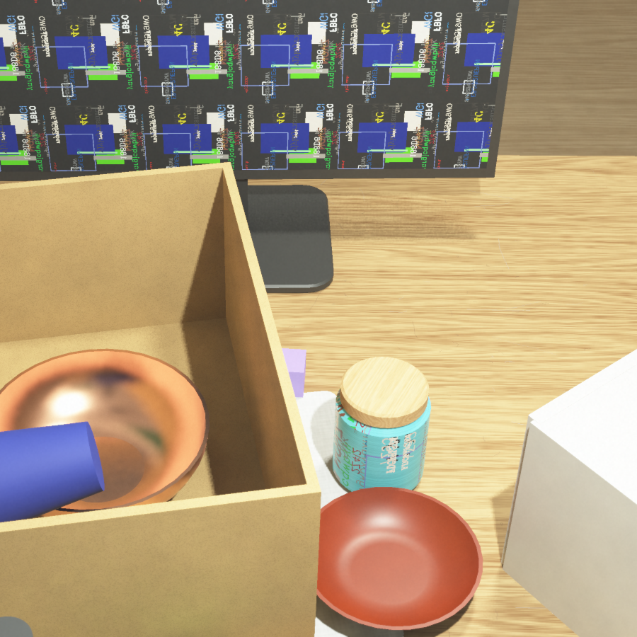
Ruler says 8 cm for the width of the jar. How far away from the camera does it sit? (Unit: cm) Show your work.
Physical size ≈ 8.0 cm (your figure)
Endpoints: (335, 422), (428, 427)
Size in pixels = √((428 − 335)² + (427 − 422)²) = 93 px
Focal length ≈ 1310 px
Distance from the camera = focal length × physical size / size in pixels = 1310 × 8.0 / 93 = 112.7 cm
